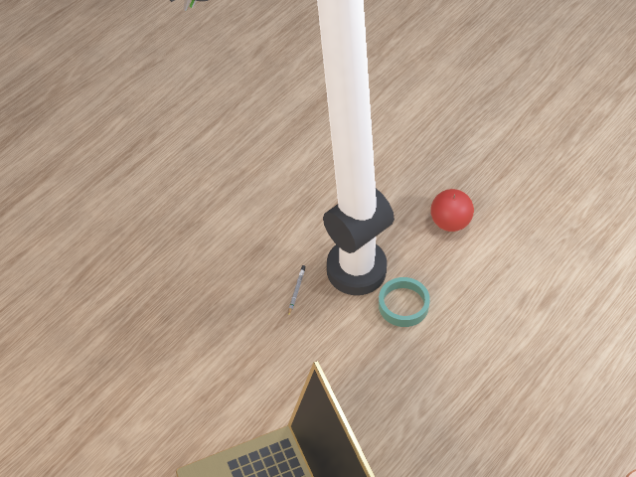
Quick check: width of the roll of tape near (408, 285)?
About 0.09 m

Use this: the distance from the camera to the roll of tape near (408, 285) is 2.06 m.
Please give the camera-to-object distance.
2.06 m

